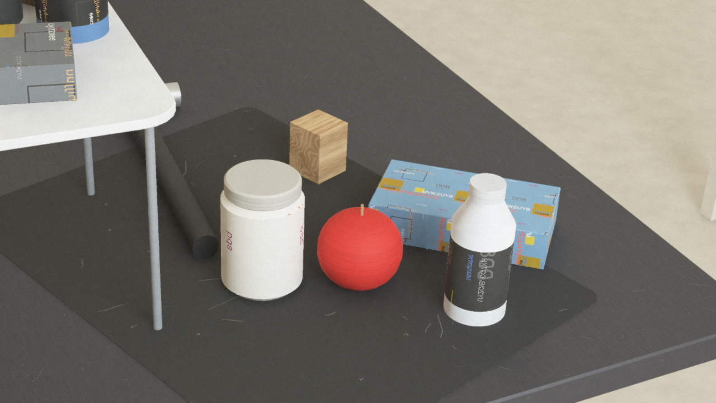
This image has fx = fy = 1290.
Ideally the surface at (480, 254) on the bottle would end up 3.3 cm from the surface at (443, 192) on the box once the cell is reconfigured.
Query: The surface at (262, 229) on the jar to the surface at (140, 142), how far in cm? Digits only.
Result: 29.2
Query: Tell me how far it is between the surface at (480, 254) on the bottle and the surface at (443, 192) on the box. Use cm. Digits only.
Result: 16.3
